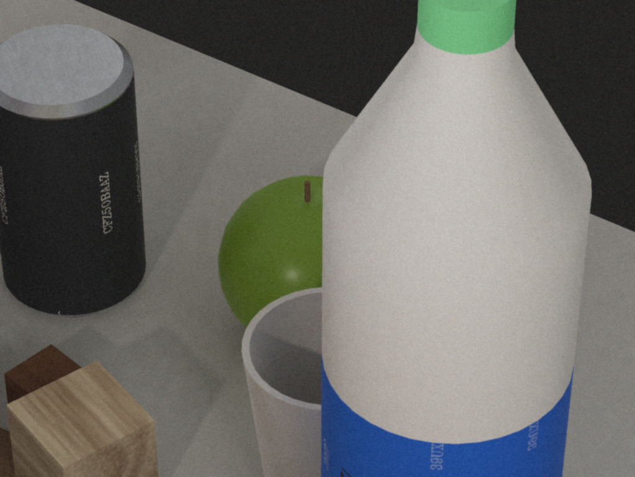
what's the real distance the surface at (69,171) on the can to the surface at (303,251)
Roughly 106 mm.

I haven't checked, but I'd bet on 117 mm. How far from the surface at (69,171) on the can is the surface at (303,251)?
Roughly 106 mm.

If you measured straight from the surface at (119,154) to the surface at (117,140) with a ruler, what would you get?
Roughly 8 mm.

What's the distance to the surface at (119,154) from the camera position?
Roughly 994 mm.

